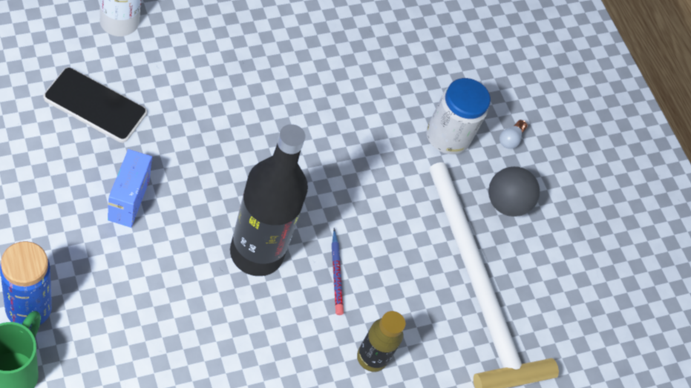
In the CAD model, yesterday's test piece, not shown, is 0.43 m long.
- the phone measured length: 0.14 m
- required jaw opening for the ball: 0.07 m
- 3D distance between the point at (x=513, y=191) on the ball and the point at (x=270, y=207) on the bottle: 0.4 m
